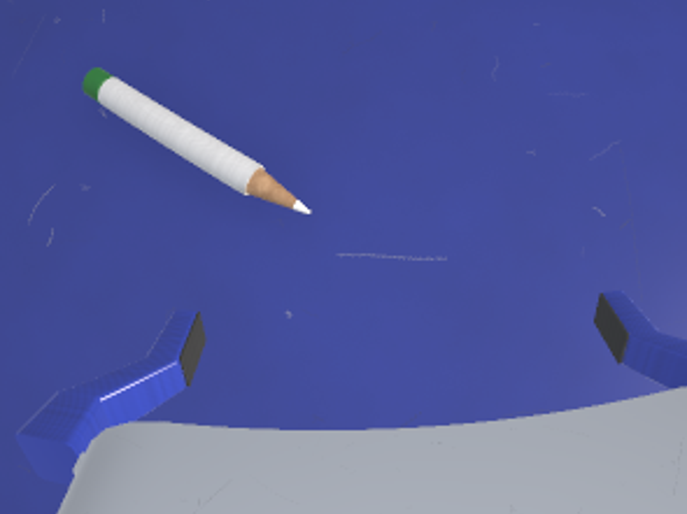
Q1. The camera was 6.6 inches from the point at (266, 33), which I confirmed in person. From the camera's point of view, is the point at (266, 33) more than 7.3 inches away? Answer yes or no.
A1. no

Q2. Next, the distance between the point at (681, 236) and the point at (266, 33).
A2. 5.9 inches

